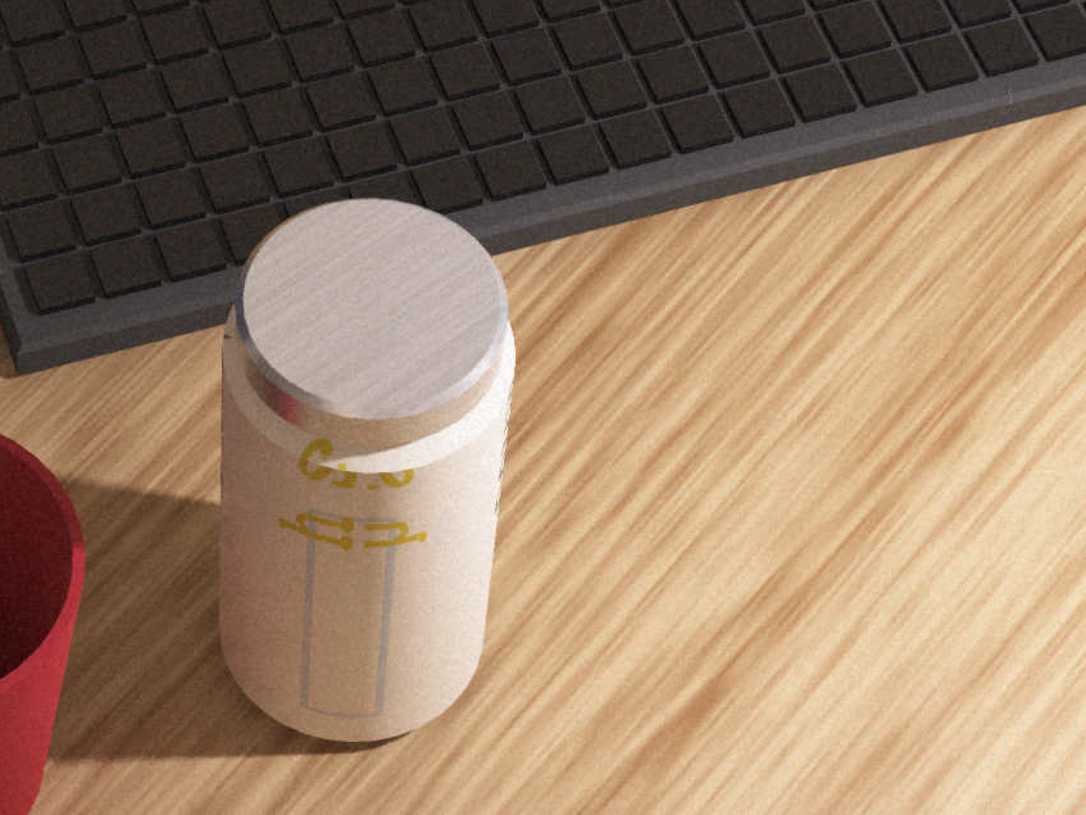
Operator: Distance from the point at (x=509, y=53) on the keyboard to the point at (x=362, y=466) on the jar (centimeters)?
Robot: approximately 25.4 cm
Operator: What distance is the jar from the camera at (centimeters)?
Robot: approximately 91.2 cm
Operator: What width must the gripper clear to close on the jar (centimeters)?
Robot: approximately 6.8 cm
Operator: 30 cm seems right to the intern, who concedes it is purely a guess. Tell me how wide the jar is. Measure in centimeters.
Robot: approximately 6.8 cm
